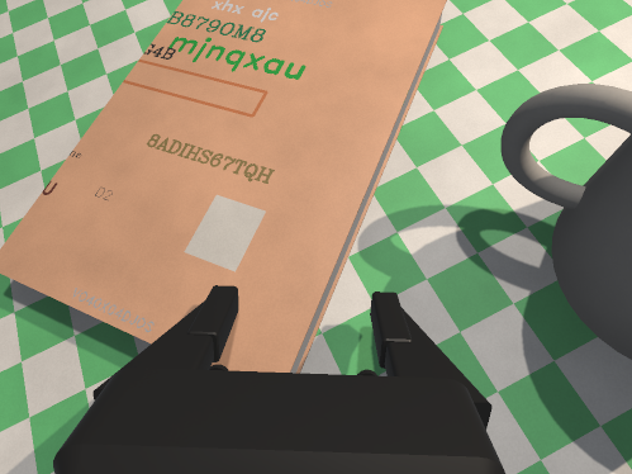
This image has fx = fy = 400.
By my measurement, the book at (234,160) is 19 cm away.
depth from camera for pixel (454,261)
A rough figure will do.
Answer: approx. 18 cm
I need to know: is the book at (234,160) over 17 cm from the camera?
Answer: yep
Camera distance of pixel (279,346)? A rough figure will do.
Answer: approx. 15 cm
